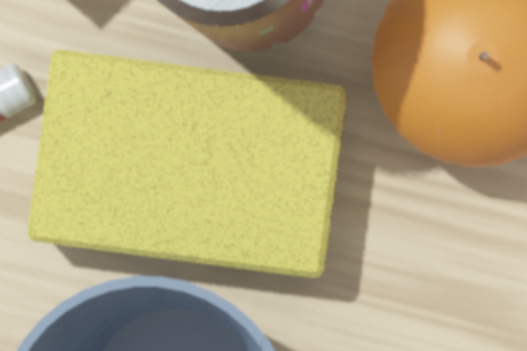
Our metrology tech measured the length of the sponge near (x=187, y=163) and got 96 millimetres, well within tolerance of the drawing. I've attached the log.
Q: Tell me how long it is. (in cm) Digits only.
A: 9.6
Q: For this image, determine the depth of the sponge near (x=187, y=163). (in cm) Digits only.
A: 61.6
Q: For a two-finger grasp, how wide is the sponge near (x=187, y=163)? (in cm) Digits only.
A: 6.2
